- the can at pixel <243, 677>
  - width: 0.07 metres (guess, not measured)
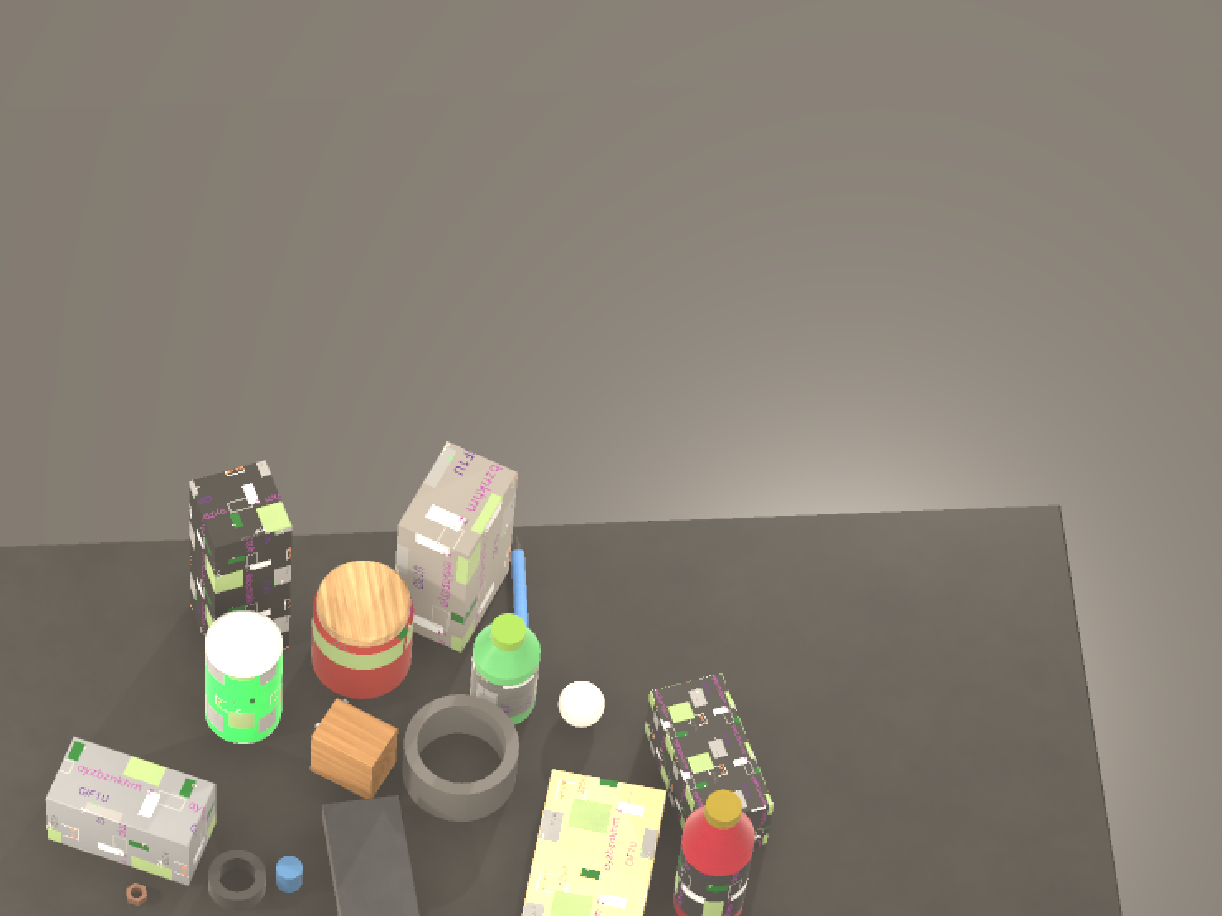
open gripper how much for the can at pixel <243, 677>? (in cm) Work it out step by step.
Distance from the camera: about 450.8 cm
Edge pixels: (205, 677), (281, 677)
Size in the image = 281 - 205 = 76 px
Focal length: about 5340 px
Actual size = distance from the camera * size in the image / focal length = 450.8 * 76 / 5340 = 6.4 cm
